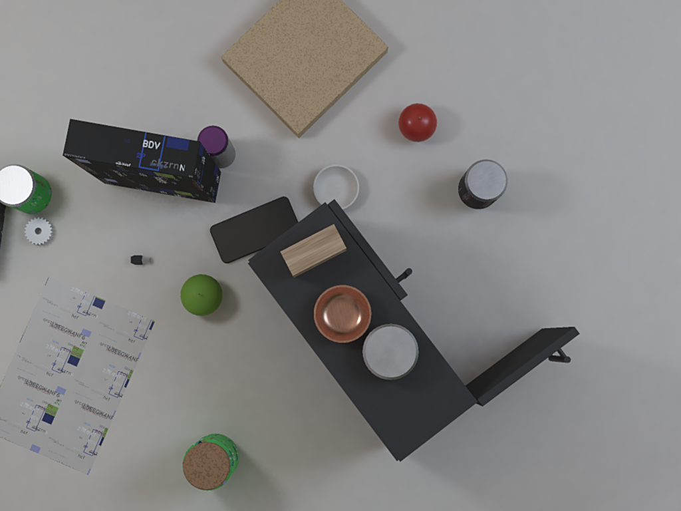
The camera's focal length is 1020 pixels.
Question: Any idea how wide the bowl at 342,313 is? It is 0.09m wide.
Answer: 0.09m

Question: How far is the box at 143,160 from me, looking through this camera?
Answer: 1.63m

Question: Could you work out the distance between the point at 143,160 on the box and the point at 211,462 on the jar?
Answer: 0.53m

